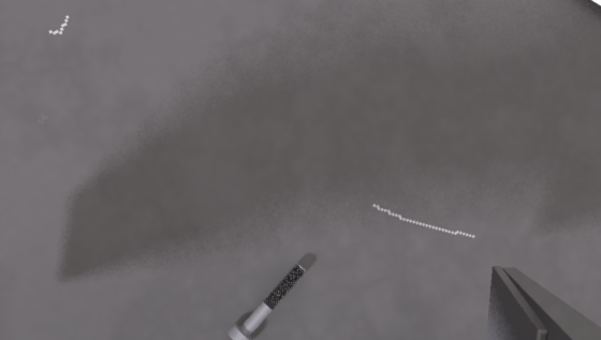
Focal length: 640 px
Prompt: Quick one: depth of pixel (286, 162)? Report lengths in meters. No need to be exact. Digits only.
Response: 0.15

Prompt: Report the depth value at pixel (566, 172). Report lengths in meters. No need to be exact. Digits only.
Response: 0.16

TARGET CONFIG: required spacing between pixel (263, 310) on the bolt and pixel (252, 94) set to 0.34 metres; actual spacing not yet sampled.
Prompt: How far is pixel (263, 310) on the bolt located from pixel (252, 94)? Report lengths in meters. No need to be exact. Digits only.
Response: 0.05

